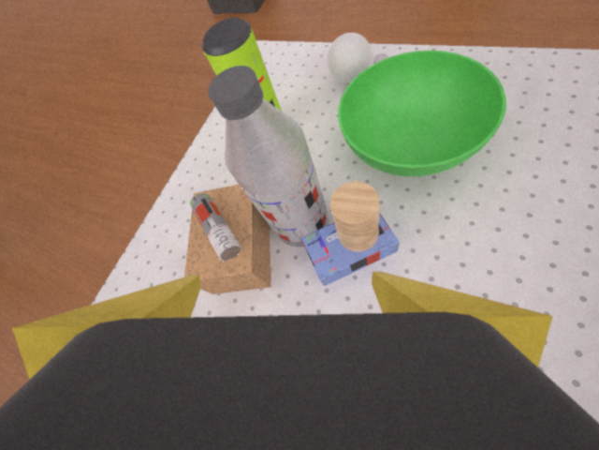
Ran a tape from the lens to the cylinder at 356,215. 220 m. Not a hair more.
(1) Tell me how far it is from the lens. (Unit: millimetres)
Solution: That 220 m doesn't fit this picture. I'd estimate 222mm.
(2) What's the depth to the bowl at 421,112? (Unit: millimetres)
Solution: About 348mm
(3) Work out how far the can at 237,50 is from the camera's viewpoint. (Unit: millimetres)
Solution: About 276mm
